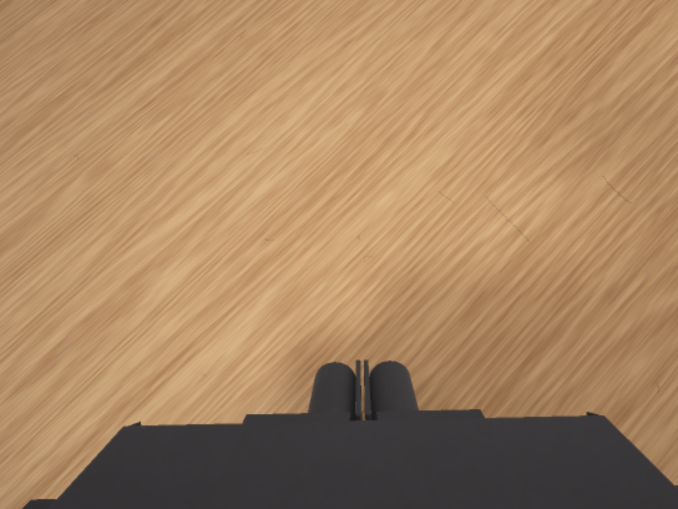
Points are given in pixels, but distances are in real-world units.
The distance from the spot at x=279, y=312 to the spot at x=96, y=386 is 77 mm.
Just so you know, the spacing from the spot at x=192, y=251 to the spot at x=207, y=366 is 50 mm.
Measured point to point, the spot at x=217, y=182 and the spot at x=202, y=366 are 81 mm apart.
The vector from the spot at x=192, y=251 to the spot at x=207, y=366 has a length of 50 mm.
